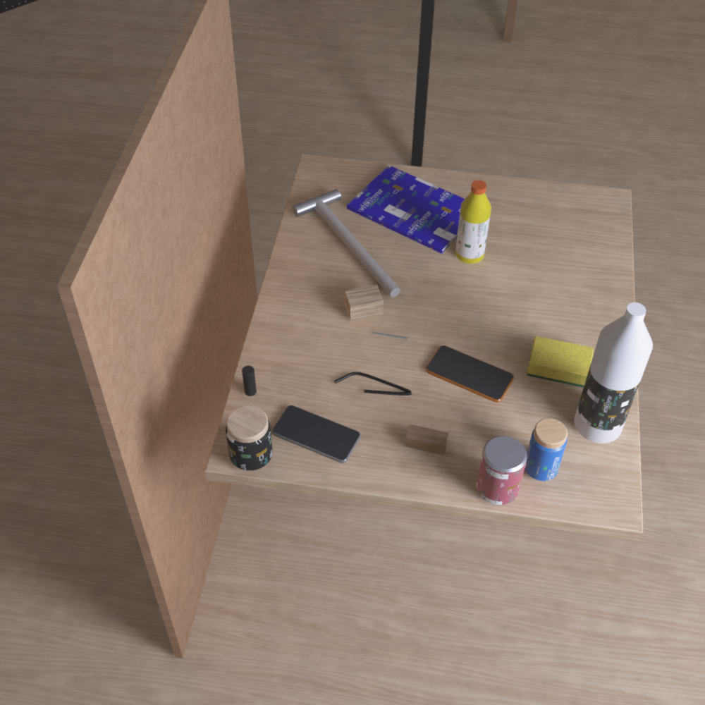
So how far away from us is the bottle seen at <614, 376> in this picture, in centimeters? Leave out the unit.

165

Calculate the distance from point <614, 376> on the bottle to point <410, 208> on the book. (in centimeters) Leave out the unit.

71

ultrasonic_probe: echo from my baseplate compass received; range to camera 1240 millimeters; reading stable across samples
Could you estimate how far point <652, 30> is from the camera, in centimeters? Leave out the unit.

420

